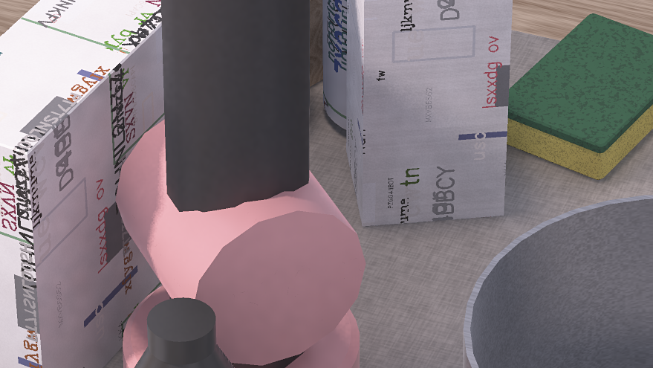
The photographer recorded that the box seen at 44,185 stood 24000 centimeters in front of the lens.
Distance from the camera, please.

About 146 centimeters, going by the photo. Is 24000 centimeters a typo?

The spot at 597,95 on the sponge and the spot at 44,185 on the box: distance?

37 centimeters.

